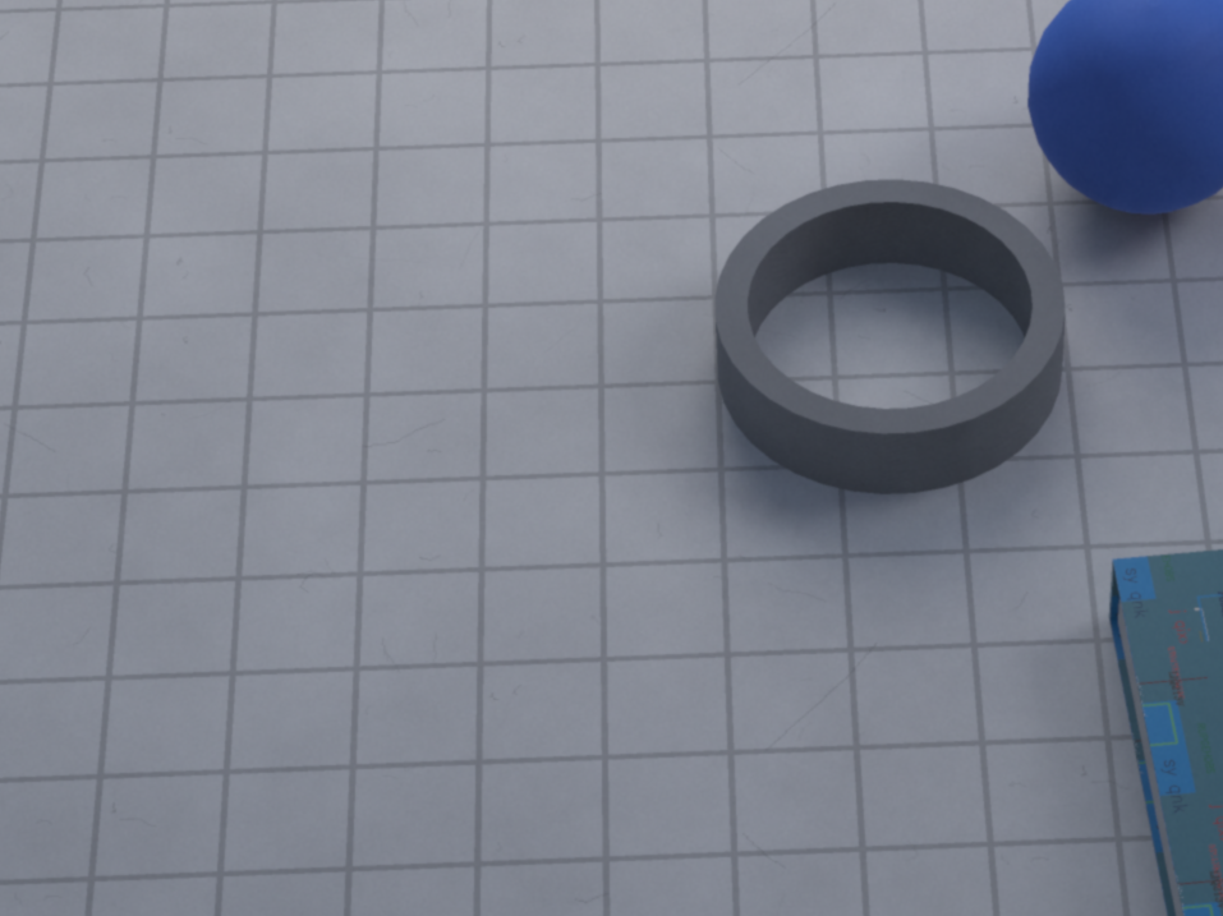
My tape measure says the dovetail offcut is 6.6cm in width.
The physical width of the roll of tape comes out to 9.2cm.
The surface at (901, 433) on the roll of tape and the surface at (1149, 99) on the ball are 11.8cm apart.
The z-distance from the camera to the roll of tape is 113cm.
